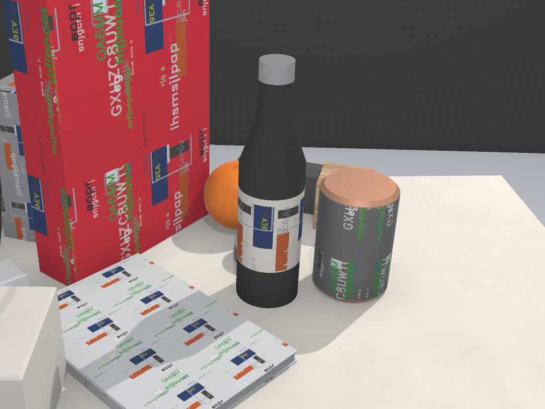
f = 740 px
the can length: 5in
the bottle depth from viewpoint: 25in
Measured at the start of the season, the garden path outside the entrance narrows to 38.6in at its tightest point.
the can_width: 2.8in
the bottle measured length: 9.3in
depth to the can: 26.2in
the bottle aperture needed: 2.3in
